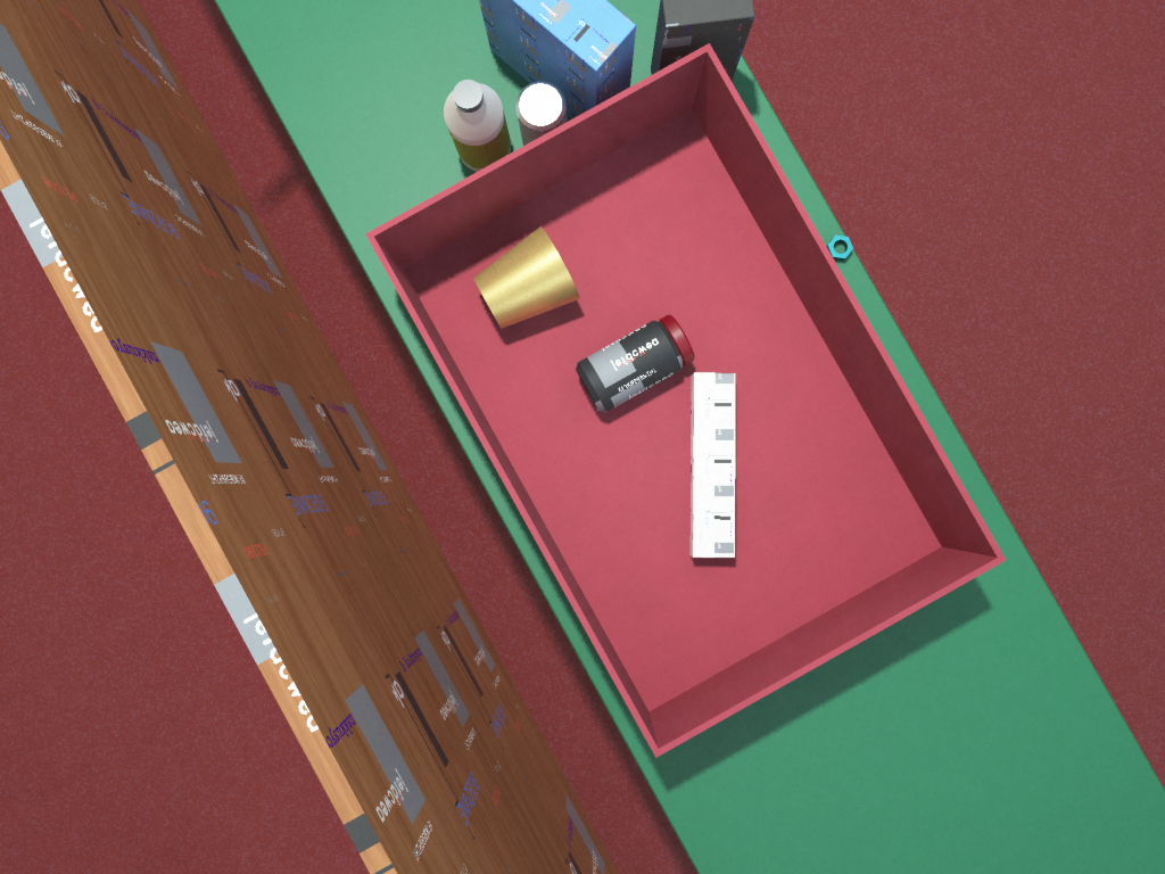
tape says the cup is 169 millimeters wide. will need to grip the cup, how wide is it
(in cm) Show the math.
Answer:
Physical size ≈ 16.9 cm (your figure)
So the width is 16.9 cm.
